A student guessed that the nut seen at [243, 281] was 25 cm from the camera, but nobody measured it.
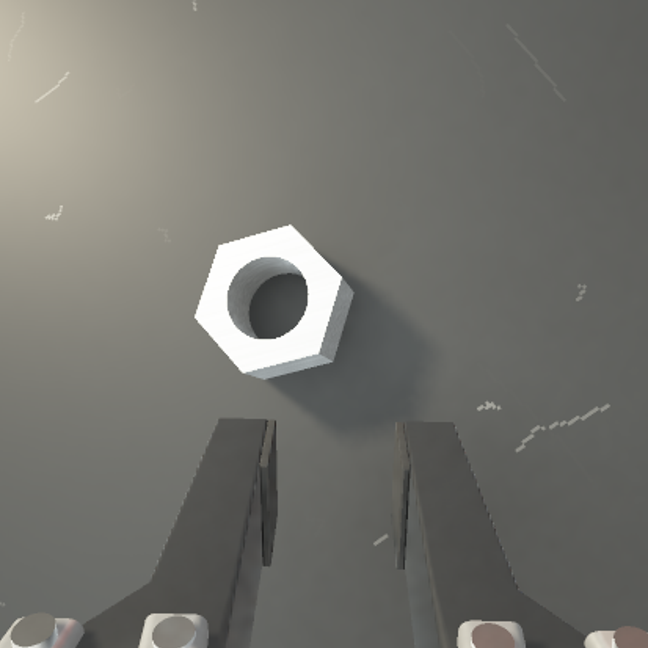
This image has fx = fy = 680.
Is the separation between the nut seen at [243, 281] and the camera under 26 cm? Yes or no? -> Yes.
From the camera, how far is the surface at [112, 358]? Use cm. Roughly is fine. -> In camera coordinates, the surface at [112, 358] has a depth of 19 cm.
